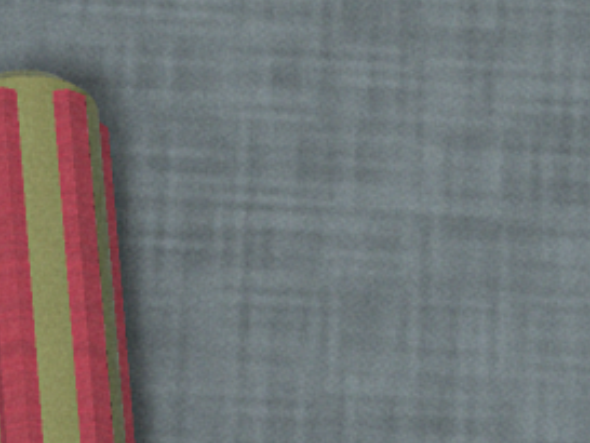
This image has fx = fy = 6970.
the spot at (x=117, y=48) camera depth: 94.2cm.
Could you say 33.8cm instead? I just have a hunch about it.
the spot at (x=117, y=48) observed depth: 94.2cm.
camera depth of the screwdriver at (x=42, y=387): 88.8cm.
